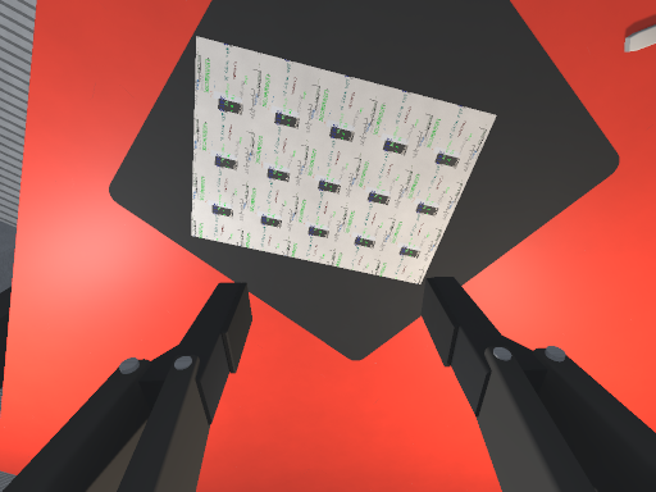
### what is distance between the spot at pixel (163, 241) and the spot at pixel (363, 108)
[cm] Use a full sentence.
Going straight from the spot at pixel (163, 241) to the spot at pixel (363, 108) covers 28.5 centimetres.

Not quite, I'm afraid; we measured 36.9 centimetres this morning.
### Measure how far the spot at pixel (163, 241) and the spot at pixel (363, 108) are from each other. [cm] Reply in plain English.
Straight-line distance, the spot at pixel (163, 241) to the spot at pixel (363, 108): 36.9 centimetres.

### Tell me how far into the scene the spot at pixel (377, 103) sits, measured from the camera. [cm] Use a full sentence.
The spot at pixel (377, 103) is at a depth of 39.7 centimetres.

